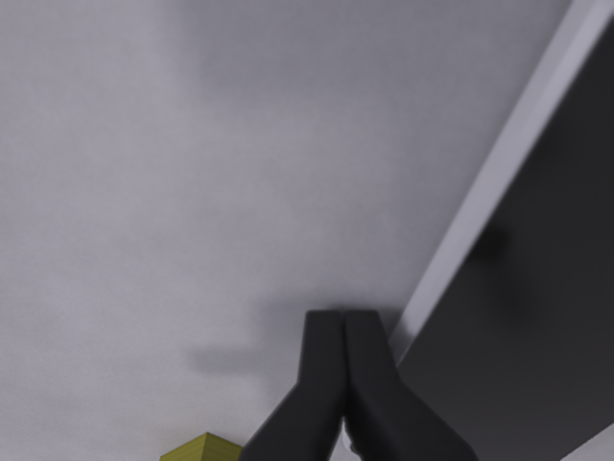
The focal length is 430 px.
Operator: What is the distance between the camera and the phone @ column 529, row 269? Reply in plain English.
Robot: It's about 8.1 centimeters away.
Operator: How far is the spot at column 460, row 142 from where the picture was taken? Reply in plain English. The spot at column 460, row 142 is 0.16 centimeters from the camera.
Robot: That 0.16 centimeters doesn't fit this picture. I'd estimate 7.4 centimeters.
